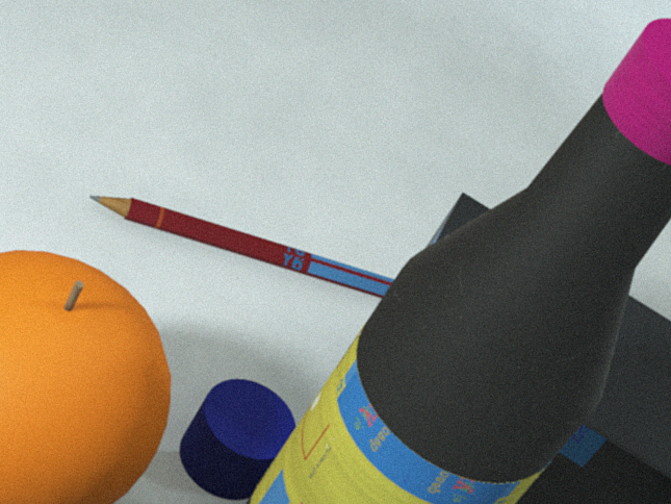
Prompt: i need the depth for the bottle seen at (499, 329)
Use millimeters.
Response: around 387 mm

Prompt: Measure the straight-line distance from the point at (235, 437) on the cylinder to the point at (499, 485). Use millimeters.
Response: around 121 mm

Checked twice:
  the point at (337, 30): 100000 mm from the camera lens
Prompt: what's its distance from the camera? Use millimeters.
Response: It looks closer to 727 mm, so I'd double-check that 100000 mm.

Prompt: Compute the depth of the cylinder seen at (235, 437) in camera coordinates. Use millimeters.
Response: around 513 mm

